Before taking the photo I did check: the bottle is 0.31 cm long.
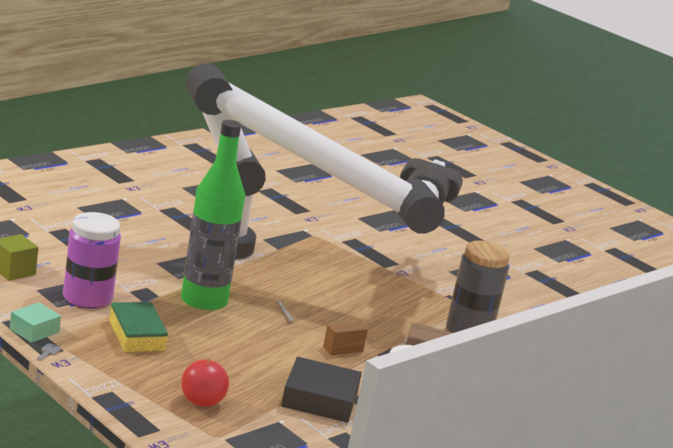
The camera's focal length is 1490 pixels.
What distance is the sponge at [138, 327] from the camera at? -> 2.19m
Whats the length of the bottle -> 0.31 cm can't be right. It looks like about 0.31m.
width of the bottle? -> 0.08m
